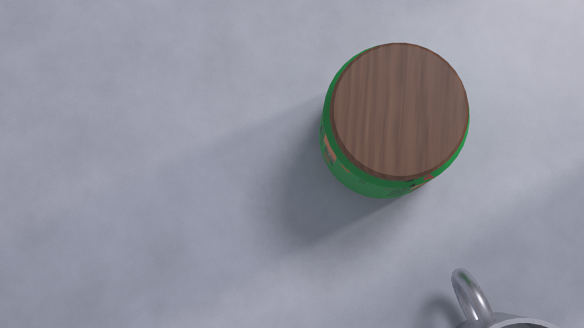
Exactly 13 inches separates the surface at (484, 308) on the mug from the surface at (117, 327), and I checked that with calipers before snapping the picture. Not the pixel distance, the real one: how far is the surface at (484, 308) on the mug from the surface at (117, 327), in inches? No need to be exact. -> 13 inches
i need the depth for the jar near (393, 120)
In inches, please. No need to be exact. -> 32 inches
